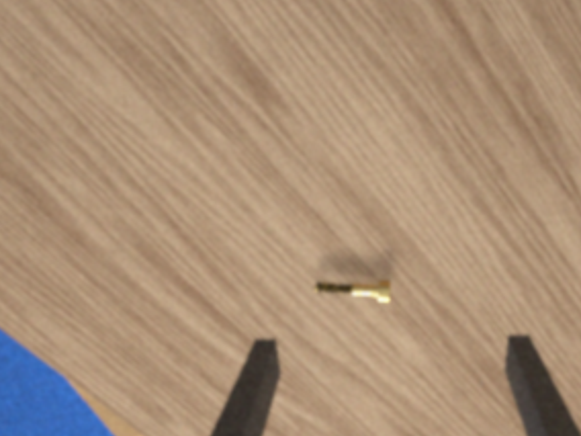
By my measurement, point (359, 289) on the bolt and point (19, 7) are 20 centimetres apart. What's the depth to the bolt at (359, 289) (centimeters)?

24 centimetres

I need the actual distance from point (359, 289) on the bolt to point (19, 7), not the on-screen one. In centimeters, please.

20 centimetres

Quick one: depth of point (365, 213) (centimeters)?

23.2 centimetres

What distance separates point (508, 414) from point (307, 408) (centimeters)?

12.6 centimetres

